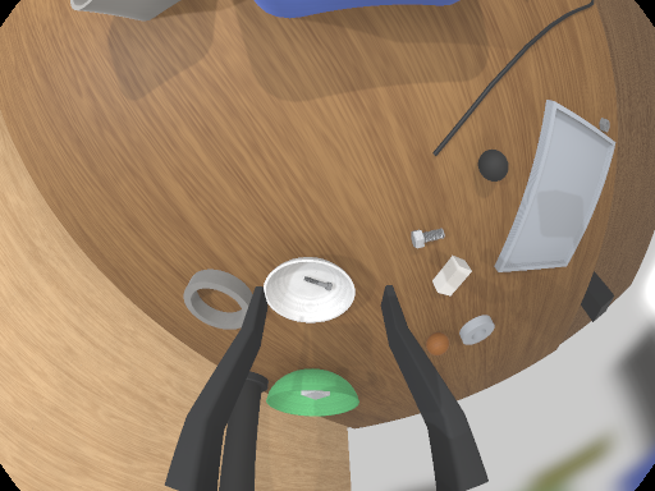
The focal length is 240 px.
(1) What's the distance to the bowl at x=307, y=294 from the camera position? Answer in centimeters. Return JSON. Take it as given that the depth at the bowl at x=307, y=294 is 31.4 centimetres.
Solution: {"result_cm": 31.4}
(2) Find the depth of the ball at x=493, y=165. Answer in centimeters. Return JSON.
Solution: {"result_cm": 18.9}
